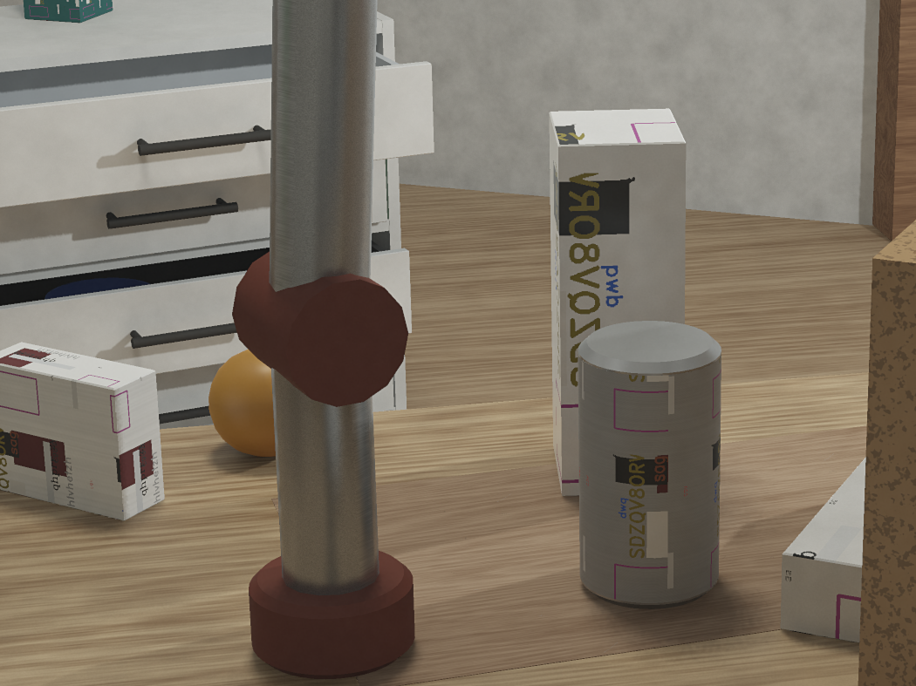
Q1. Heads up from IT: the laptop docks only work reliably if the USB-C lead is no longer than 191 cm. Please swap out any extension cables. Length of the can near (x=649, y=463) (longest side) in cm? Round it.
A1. roughly 13 cm

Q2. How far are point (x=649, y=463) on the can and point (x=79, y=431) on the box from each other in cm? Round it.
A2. roughly 31 cm

